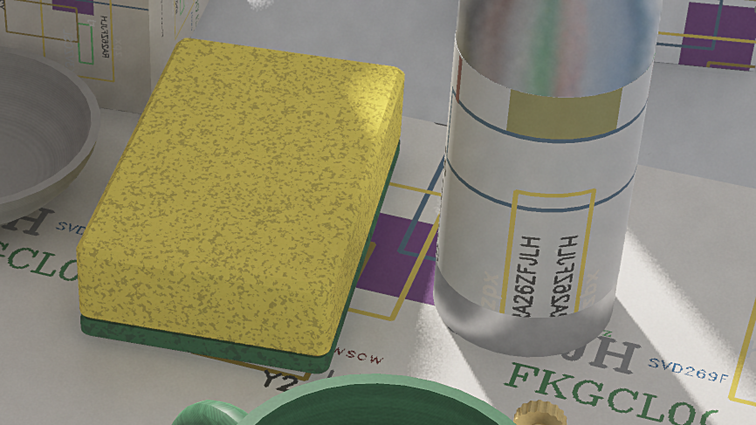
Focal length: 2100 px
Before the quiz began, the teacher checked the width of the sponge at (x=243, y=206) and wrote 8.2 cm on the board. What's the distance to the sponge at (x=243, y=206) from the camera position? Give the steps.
Real span = 8.2 cm, as given
Edges: (110, 178), (375, 223)
Span in the image = sqrt((375 - 110)^2 + (223 - 178)^2) = 269 px
Depth = focal length * real span / span in the image = 2100 * 8.2 / 269 = 64.0 cm
